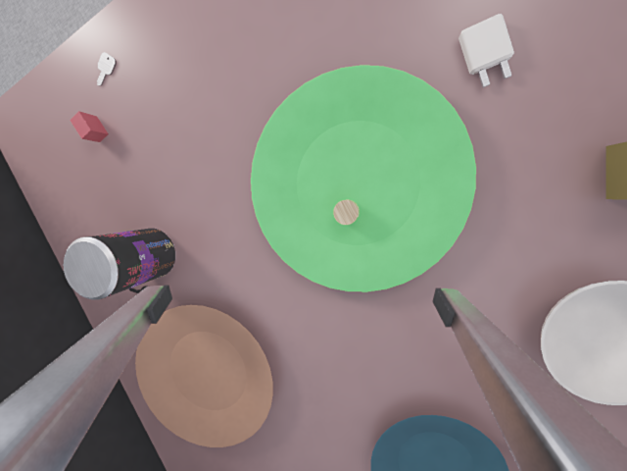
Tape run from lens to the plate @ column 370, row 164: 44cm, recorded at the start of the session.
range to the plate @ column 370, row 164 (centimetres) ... 44
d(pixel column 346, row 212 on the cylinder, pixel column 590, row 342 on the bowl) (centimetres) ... 38
